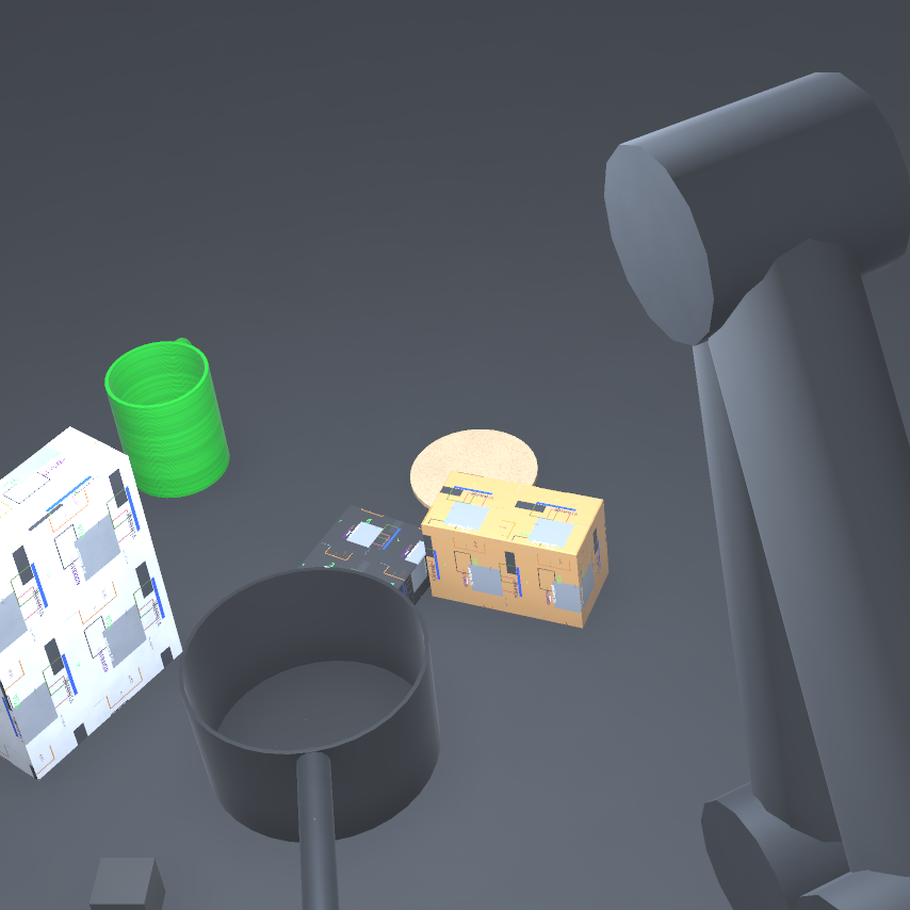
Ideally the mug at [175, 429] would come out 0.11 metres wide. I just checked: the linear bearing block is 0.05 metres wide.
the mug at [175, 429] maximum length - 0.13 metres
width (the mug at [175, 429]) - 0.08 metres
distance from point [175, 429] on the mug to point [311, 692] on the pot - 0.26 metres
